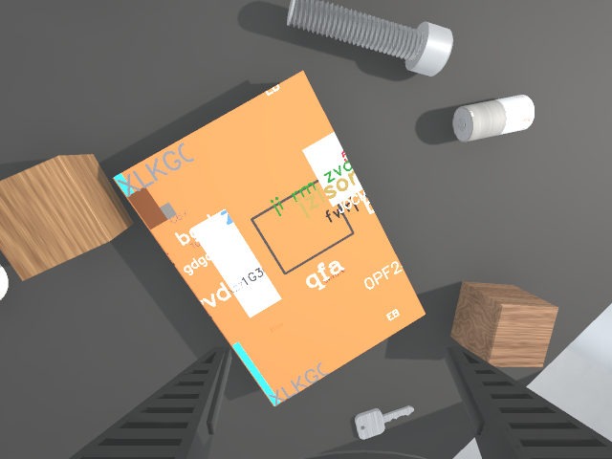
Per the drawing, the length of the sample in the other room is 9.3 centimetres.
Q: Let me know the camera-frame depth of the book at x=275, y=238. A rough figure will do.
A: I'd say 26 centimetres.
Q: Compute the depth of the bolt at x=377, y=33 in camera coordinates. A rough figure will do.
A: 25 centimetres from the camera.
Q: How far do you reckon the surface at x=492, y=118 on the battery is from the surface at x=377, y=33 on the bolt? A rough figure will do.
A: About 10 centimetres, straight-line.
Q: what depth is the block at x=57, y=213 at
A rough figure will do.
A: The depth is 21 centimetres.
